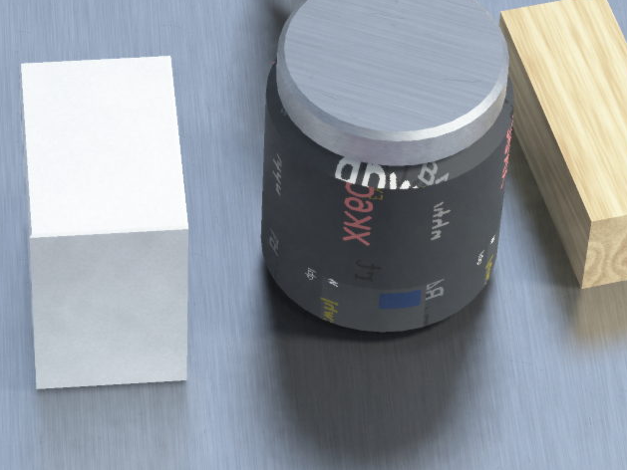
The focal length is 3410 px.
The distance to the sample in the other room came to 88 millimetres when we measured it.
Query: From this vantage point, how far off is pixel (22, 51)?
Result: ~1151 millimetres
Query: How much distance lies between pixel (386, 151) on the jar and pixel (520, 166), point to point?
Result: ~124 millimetres
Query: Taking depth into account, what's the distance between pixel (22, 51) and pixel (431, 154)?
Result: ~195 millimetres
